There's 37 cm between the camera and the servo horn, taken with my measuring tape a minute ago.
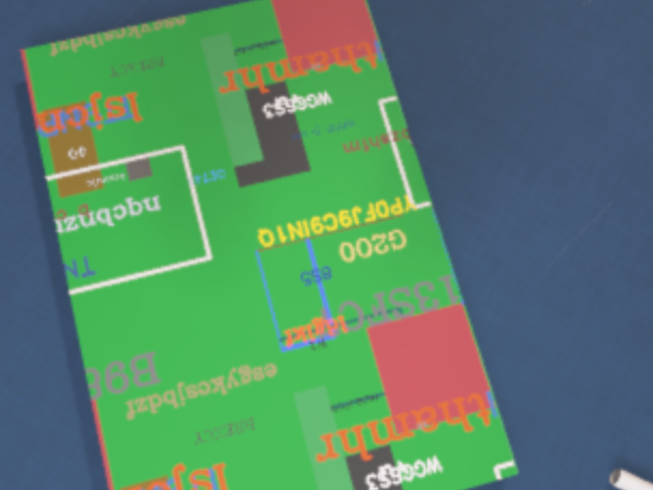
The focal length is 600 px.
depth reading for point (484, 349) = 22.5 cm
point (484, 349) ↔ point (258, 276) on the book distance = 8.9 cm
